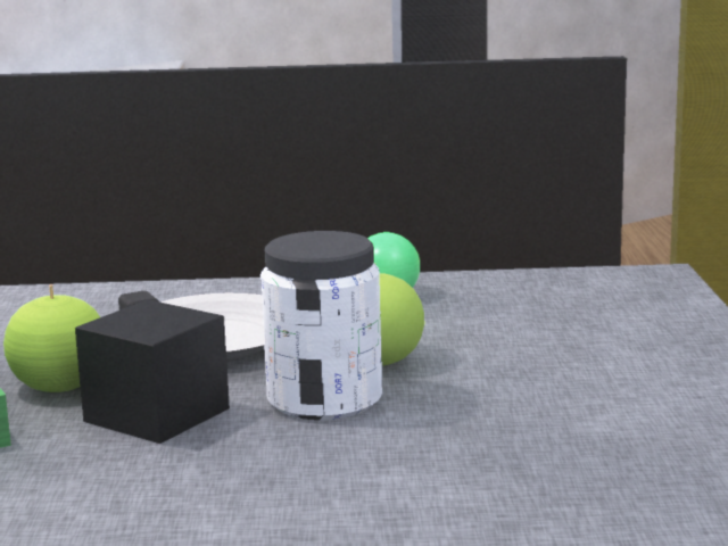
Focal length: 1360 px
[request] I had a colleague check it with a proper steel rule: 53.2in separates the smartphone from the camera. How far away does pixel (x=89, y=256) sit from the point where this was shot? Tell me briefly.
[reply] 63.4in or so.
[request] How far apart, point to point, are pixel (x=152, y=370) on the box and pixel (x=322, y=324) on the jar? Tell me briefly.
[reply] 4.6in or so.
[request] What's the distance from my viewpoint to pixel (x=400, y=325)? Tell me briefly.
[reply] 39.5in, roughly.
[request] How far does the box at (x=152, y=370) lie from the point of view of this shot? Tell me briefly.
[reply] 35in, roughly.
